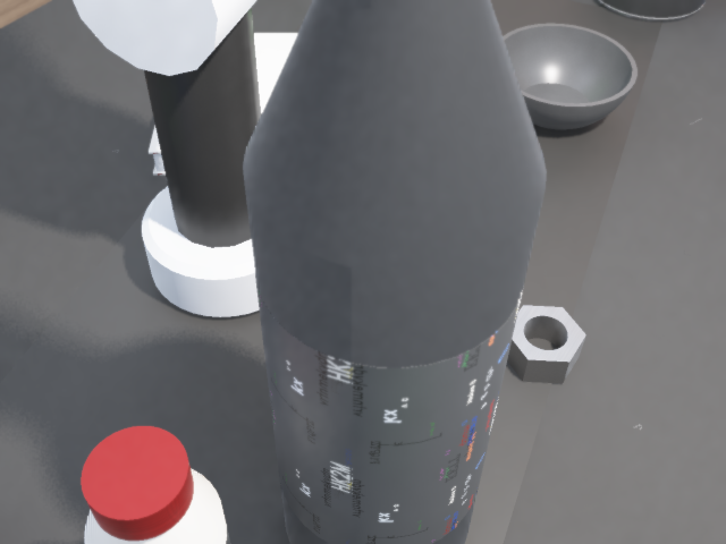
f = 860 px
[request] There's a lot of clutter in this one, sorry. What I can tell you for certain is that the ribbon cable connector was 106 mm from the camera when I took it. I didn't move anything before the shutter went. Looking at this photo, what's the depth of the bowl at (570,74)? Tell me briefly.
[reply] About 549 mm.
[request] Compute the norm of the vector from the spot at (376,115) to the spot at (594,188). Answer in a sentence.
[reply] I'd say 337 mm.
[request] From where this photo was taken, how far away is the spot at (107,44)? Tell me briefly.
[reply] Somewhere near 323 mm.
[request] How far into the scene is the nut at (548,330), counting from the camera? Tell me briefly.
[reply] 409 mm.
